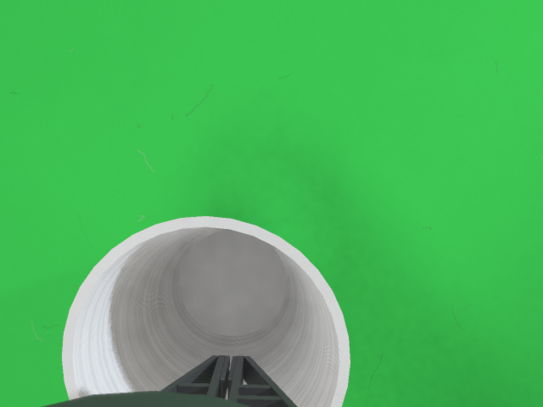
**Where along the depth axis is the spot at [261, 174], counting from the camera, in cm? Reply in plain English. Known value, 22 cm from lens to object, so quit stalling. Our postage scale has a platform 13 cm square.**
The camera is 22 centimetres from the spot at [261, 174].

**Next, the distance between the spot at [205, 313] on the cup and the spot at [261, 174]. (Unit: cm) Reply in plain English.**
It comes to 6.5 centimetres.

